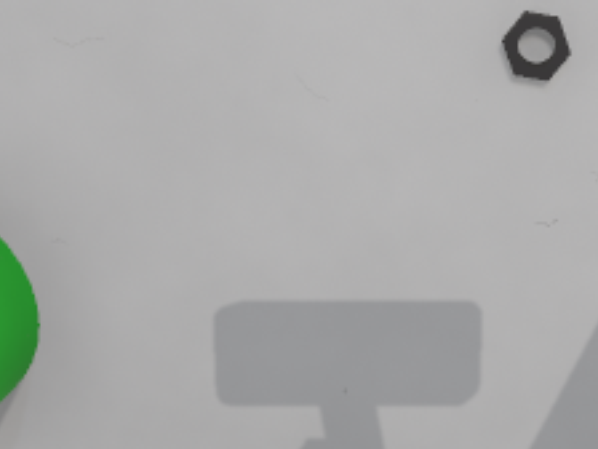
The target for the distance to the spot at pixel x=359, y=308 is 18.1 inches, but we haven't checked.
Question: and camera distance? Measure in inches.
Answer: 14.1 inches

